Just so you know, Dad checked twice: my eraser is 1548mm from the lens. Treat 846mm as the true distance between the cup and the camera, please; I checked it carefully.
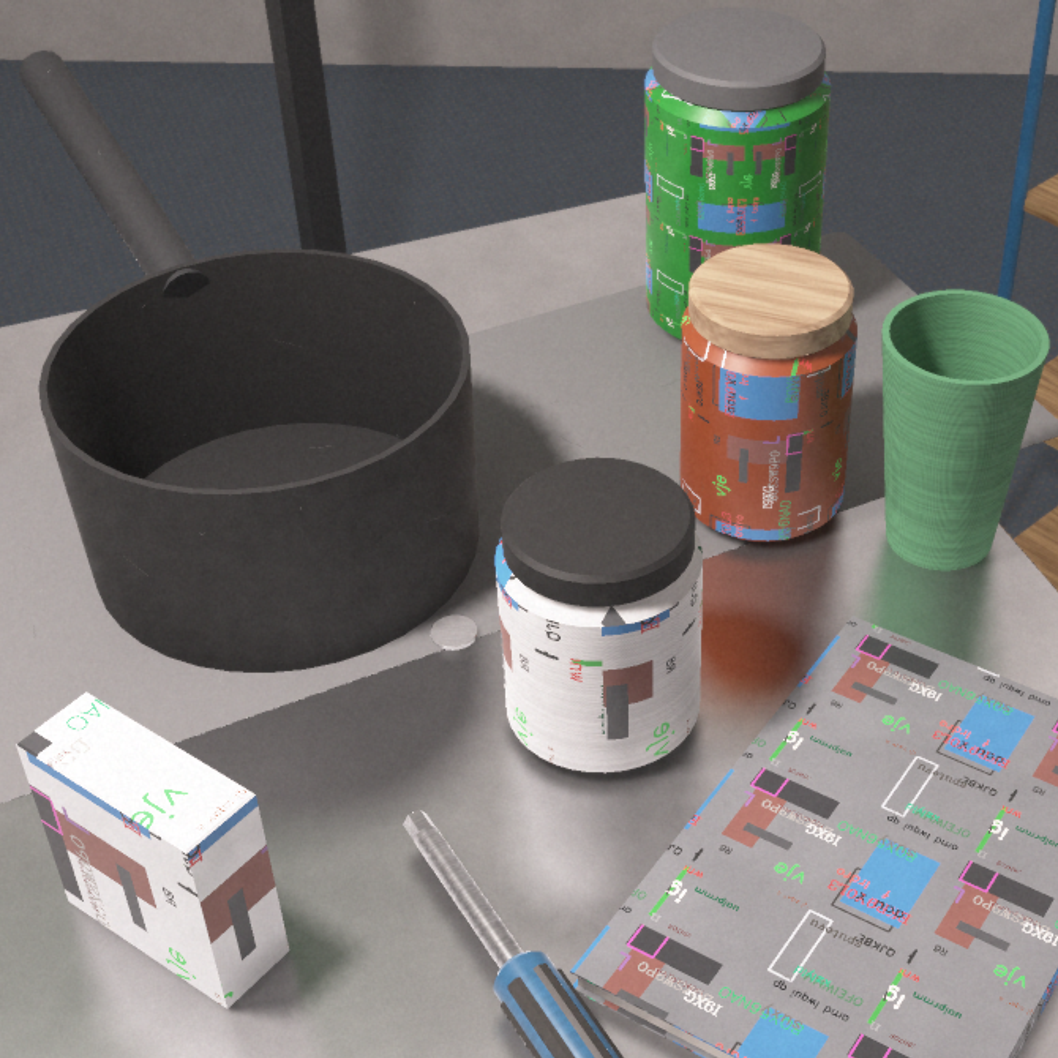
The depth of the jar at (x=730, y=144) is 960mm.
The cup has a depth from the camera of 846mm.
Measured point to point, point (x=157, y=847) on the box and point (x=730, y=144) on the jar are 482mm apart.
